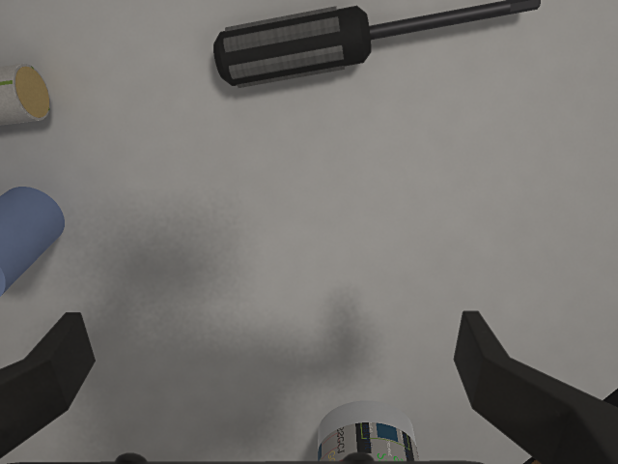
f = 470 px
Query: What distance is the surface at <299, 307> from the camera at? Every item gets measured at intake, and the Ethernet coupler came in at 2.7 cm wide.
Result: 24 cm
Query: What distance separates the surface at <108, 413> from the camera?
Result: 28.4 cm
